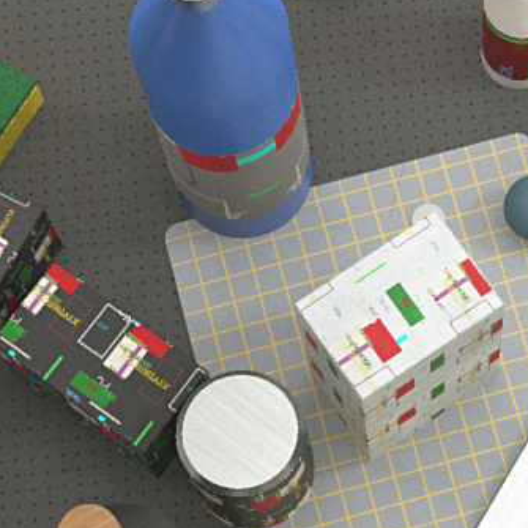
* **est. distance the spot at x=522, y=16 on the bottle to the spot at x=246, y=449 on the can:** 1 foot
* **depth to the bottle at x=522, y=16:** 4.5 feet
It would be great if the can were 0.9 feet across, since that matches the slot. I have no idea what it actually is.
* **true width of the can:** 0.2 feet
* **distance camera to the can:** 4.3 feet
